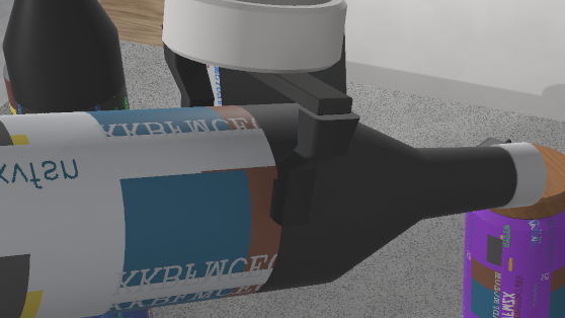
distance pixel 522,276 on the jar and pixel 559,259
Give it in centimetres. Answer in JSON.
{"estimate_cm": 2.5}

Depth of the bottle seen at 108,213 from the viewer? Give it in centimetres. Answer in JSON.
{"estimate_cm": 41.2}

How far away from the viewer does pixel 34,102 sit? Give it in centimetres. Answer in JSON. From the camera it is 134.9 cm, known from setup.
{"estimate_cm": 134.9}

